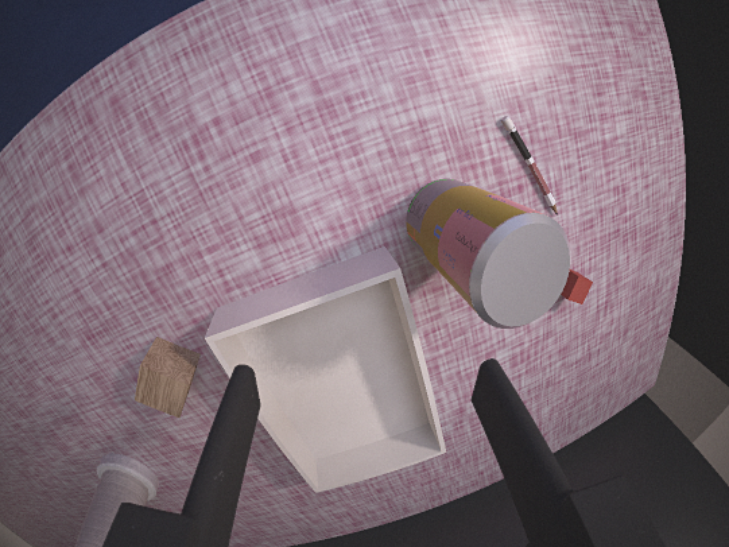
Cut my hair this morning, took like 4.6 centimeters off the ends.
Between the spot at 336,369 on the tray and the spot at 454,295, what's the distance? The segment joining the spot at 336,369 on the tray and the spot at 454,295 has a length of 13 centimeters.
